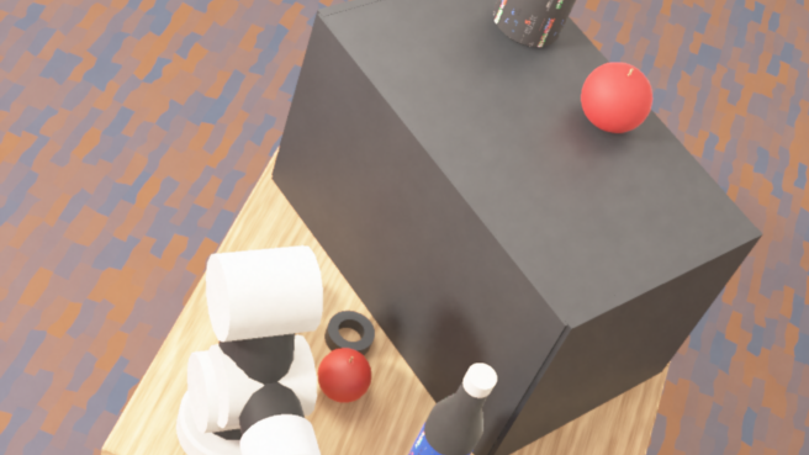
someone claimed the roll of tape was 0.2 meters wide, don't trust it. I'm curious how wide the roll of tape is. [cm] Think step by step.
Distance: about 166.9 cm
Edges: (326, 329), (374, 334)
Apparent span = sqrt((374 - 326)^2 + (334 - 329)^2) = 48 px
Focal length: about 1410 px
True span = distance * apparent span / focal length = 166.9 * 48 / 1410 = 5.7 cm
